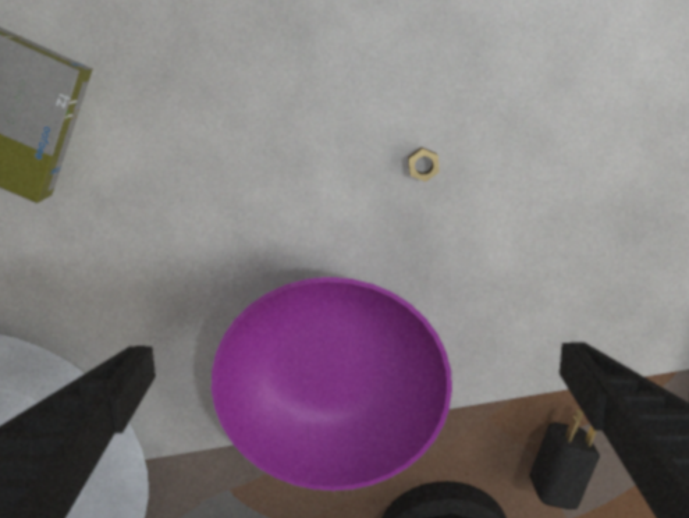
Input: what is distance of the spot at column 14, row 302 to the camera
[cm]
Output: 40cm
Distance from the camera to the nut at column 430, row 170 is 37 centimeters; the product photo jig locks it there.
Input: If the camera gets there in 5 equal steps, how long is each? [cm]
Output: 7.4cm
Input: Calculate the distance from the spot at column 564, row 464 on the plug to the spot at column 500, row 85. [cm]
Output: 22.8cm
